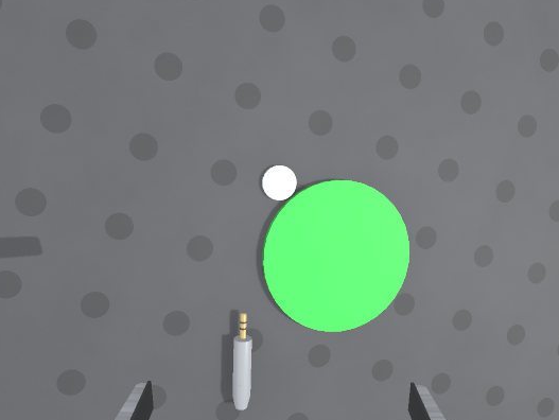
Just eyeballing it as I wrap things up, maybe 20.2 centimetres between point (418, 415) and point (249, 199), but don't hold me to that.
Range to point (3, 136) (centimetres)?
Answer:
20 centimetres.
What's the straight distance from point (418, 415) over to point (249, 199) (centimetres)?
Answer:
14.6 centimetres.
